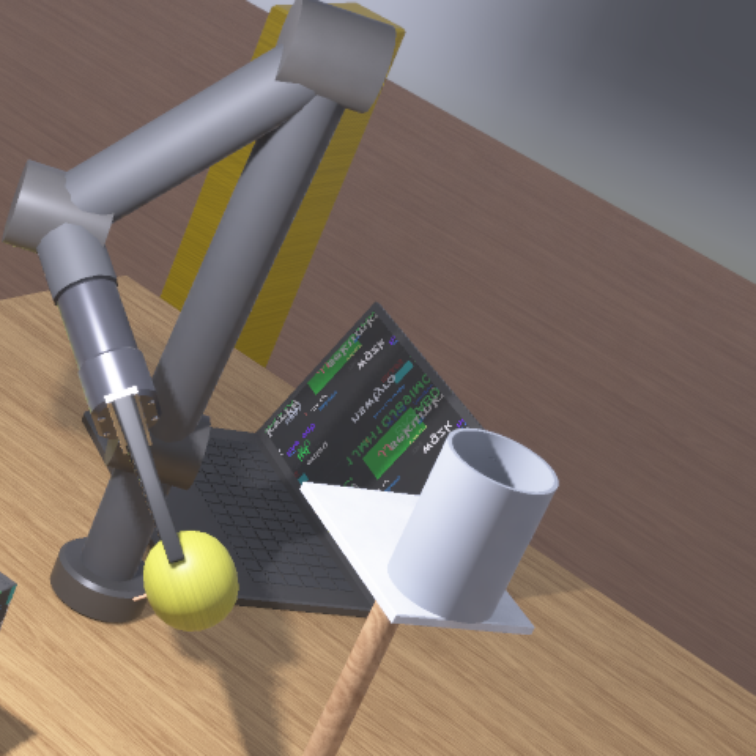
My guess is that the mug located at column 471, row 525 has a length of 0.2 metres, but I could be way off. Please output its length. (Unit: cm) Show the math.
Distance ~ 134.7 cm
Edges: (428, 609), (513, 440)
Size in the image = sqrt((513 - 428)**2 + (609 - 440)**2) = 189 px
Focal length ~ 2010 px
Actual size = distance * size in the image / focal length = 134.7 * 189 / 2010 = 12.7 cm
